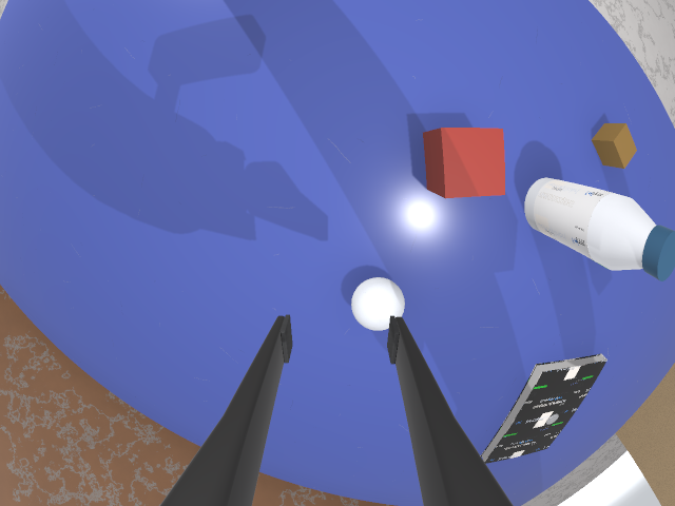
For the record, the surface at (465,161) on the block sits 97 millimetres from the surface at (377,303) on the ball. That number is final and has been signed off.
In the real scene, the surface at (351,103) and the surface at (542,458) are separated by 560 millimetres, point to point.
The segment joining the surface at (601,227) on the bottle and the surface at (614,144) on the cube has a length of 105 millimetres.
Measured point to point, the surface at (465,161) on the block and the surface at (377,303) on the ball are 97 millimetres apart.
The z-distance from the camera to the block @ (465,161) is 139 millimetres.
